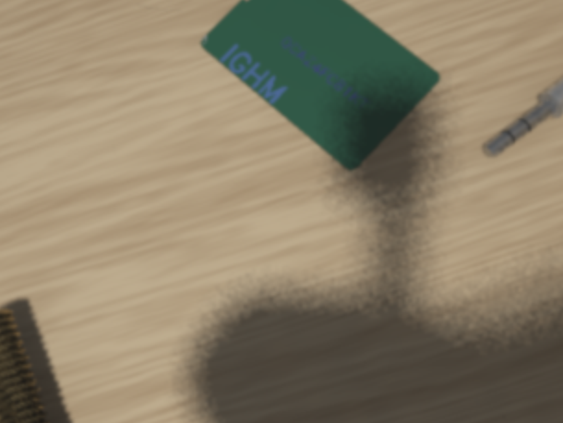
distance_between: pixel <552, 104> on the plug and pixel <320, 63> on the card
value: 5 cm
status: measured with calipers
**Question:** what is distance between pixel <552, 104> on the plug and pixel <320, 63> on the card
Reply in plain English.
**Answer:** You said it's 5 cm.

